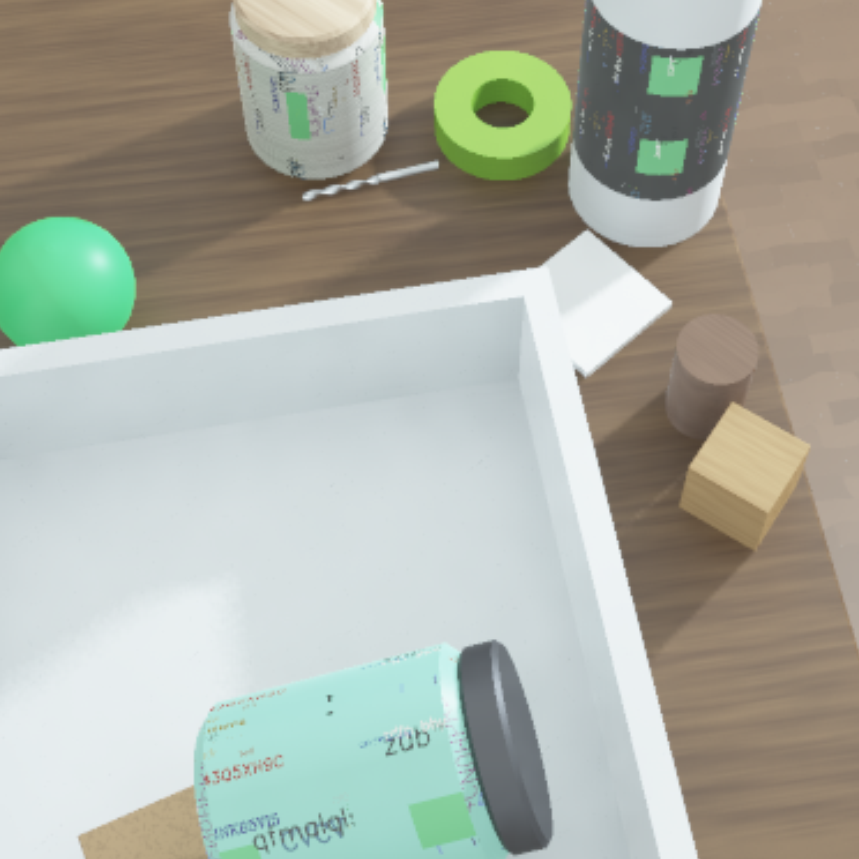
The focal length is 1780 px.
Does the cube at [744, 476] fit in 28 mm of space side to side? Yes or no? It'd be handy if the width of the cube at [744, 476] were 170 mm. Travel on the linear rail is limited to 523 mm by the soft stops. No
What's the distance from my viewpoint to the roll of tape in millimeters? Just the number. 891
